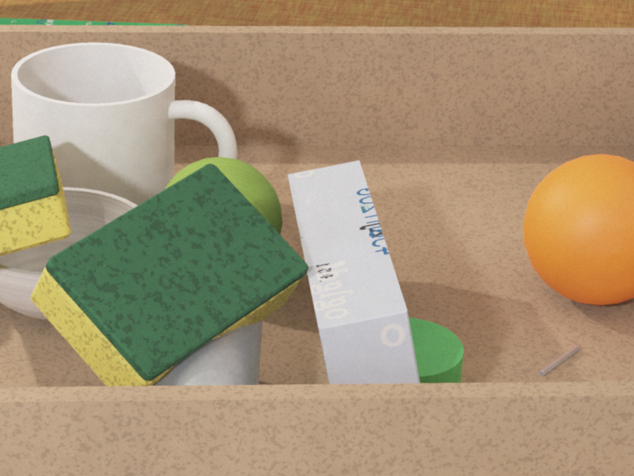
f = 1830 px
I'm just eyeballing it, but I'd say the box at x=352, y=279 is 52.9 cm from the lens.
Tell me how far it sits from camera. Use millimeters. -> 798 mm.
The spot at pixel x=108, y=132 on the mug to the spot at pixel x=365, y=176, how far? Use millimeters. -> 182 mm.
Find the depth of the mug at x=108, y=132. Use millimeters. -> 945 mm.
